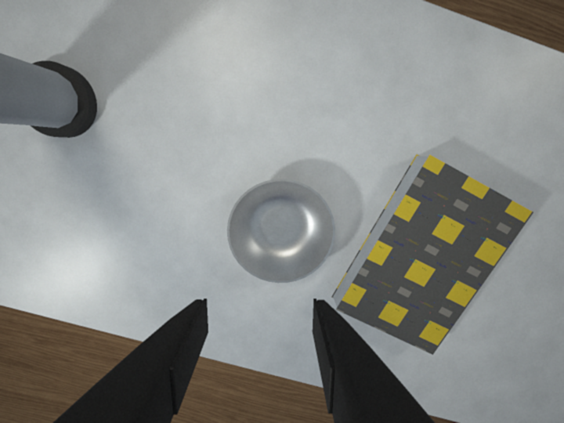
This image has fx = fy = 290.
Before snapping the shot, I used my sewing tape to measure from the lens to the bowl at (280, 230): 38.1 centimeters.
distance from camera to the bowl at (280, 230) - 38.1 centimeters
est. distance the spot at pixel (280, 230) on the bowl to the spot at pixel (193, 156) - 14.8 centimeters
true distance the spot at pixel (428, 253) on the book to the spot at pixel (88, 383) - 158.9 centimeters
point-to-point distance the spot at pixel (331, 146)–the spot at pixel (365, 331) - 27.1 centimeters
